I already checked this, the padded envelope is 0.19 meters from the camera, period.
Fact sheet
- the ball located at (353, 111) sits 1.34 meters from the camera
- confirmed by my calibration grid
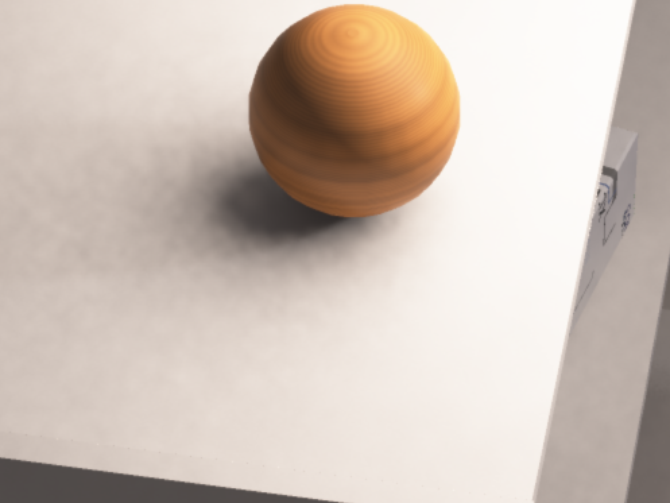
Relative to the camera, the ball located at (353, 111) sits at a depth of 1.34 meters.
